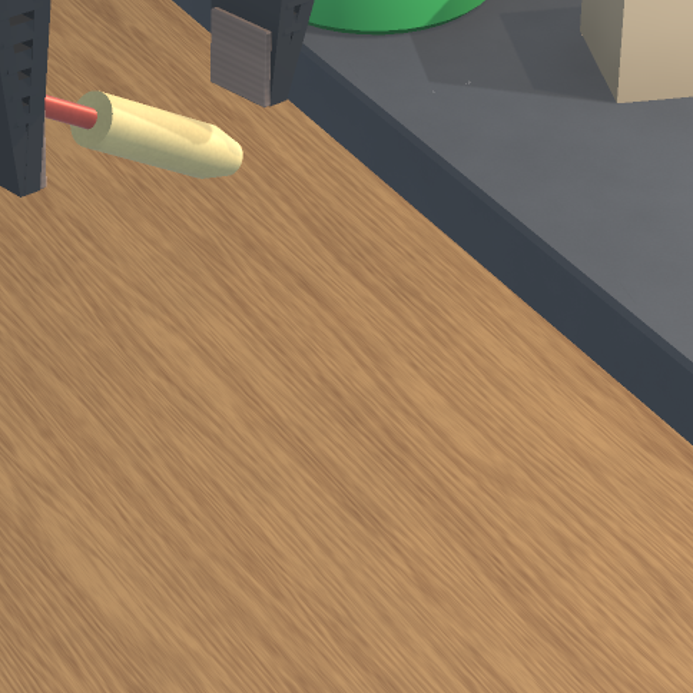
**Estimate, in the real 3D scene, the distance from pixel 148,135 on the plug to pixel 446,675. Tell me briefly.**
Straight line: 1.166m.

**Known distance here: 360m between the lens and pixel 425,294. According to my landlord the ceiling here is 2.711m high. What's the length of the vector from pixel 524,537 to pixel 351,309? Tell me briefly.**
They're about 0.276m apart.

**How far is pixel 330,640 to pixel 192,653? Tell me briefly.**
It comes to 0.085m.

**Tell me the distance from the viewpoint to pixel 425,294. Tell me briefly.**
I think there's been a mix-up: it looks like 1.951m, not 360m.

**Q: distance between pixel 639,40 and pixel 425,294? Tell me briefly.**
roughly 1.003m

